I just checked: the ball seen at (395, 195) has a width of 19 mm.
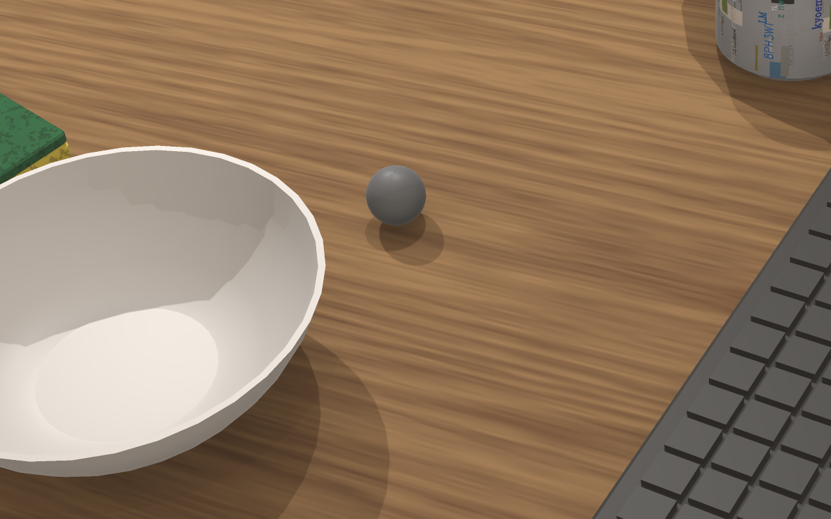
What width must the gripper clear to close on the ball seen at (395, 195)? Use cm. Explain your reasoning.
Real size ≈ 1.9 cm (given)
There's nothing to calculate: the width is 1.9 cm.
